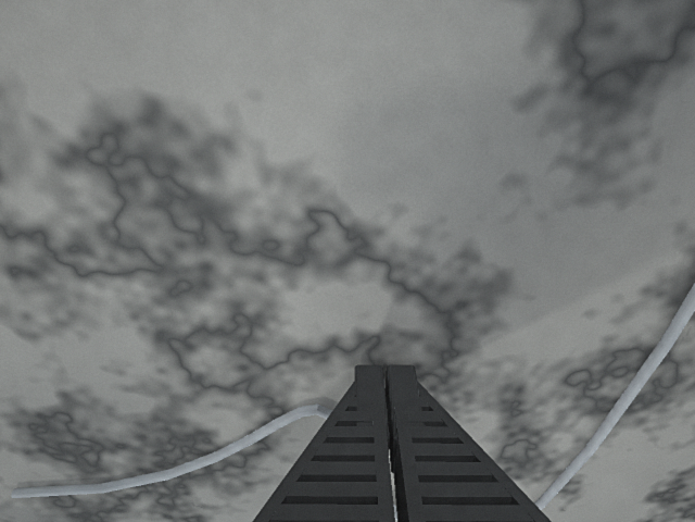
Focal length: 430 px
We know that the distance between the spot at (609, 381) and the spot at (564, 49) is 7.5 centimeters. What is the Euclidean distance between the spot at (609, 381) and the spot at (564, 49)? 7.5 centimeters.
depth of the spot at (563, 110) Approximately 6.6 centimeters.
